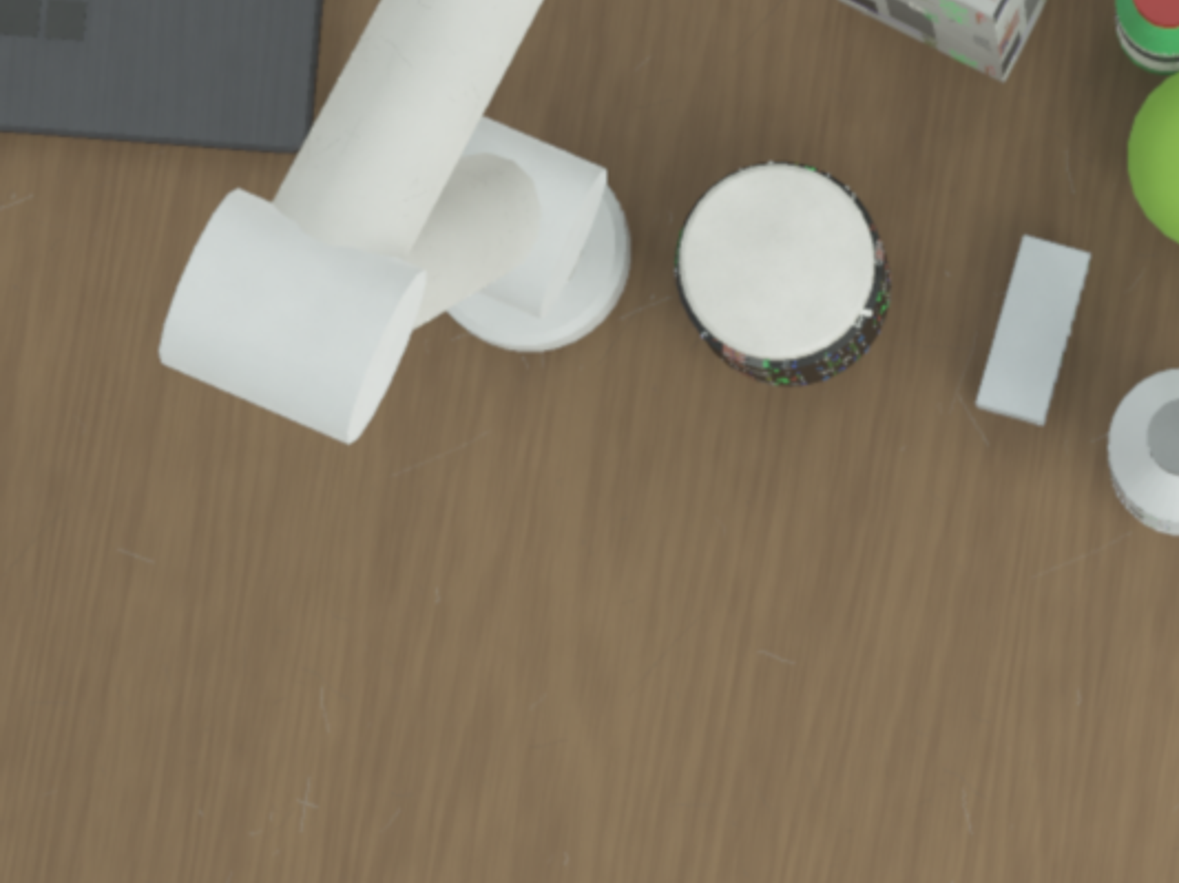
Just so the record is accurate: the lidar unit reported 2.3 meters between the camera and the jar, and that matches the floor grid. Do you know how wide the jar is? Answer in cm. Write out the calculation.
Depth ≈ 230.0 cm (as stated)
Edges: (690, 320), (874, 228)
Size in pixels = √((874 − 690)² + (320 − 228)²) = 206 px
Focal length ≈ 6670 px
True size = depth × size in pixels / focal length = 230.0 × 206 / 6670 = 7.1 cm
